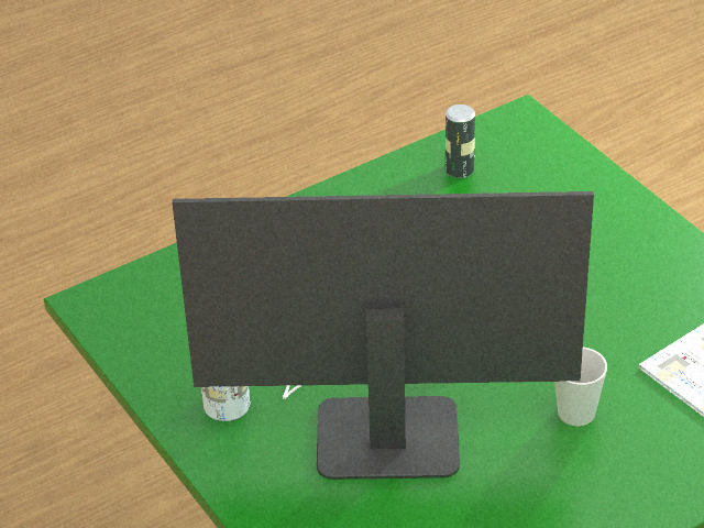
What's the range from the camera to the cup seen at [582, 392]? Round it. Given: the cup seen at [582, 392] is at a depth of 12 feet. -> 12 feet
